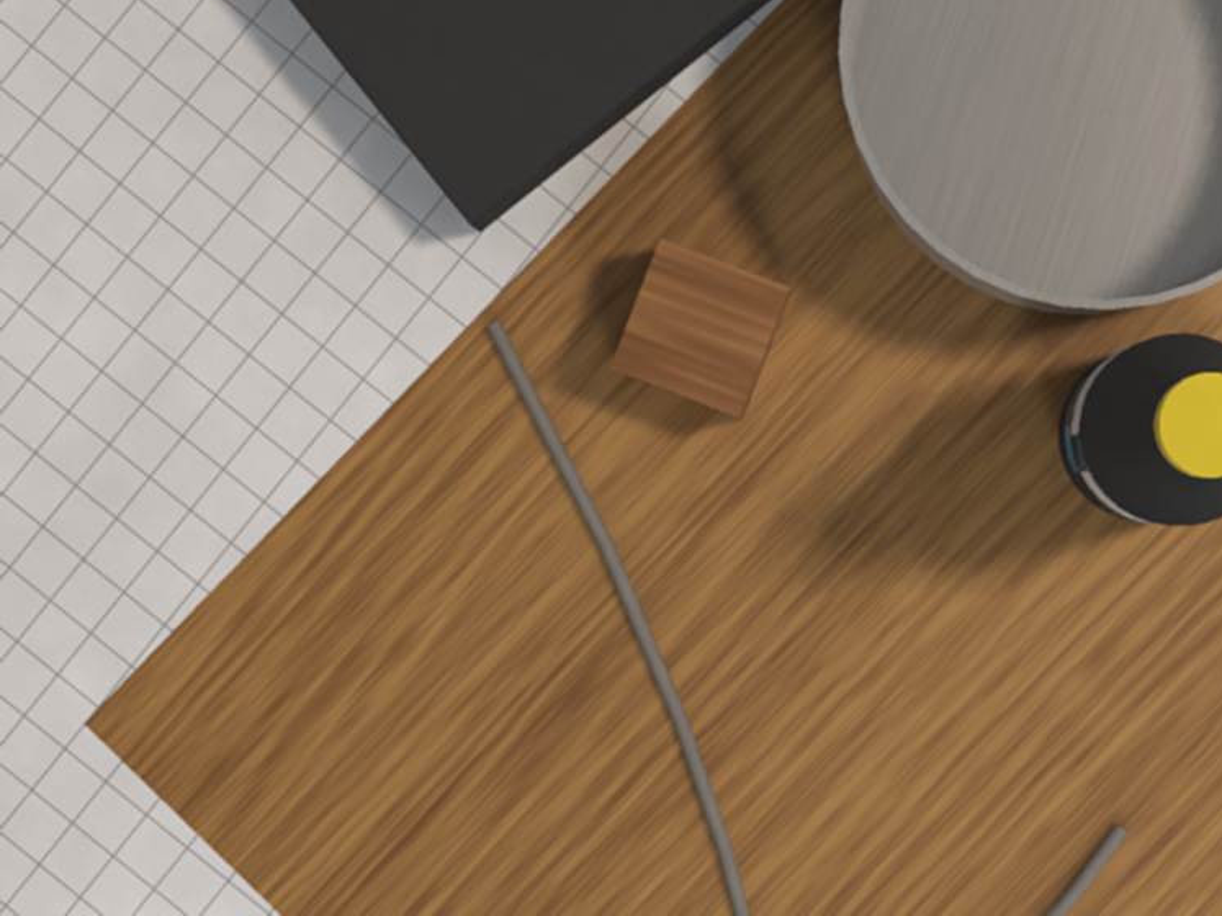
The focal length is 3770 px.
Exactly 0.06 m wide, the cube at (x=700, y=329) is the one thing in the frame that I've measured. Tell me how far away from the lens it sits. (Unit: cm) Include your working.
Real size = 6.0 cm (from the question)
Endpoints: (635, 303), (767, 354)
Size in the image = √((767 − 635)² + (354 − 303)²) = 142 px
Distance from the camera = focal length × real size / size in the image = 3770 × 6.0 / 142 = 159.3 cm
